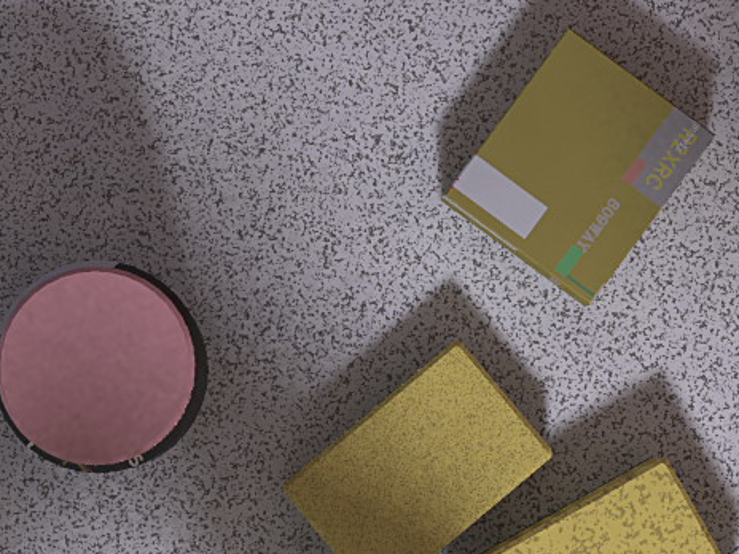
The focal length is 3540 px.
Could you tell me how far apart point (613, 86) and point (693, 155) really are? 4 centimetres
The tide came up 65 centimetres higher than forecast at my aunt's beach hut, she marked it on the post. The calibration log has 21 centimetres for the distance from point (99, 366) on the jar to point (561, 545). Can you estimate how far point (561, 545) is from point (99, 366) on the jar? 21 centimetres
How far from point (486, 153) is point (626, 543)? 17 centimetres
